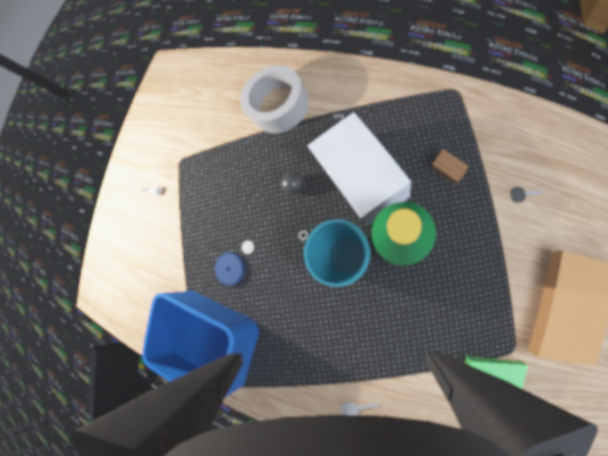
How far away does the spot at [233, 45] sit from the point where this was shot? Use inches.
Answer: 61.3
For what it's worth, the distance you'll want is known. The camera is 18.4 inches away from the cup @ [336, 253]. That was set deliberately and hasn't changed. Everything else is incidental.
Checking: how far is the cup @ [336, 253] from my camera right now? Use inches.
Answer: 18.4
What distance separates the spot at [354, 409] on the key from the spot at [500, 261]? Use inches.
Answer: 12.1
